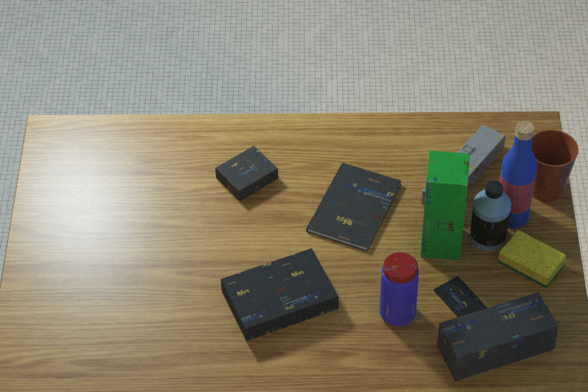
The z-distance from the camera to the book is 2.75 m.
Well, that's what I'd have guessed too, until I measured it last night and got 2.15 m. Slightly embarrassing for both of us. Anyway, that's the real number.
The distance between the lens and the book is 2.15 m.
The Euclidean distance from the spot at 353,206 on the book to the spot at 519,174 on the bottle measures 0.25 m.
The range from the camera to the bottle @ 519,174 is 2.05 m.
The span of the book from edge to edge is 0.09 m.
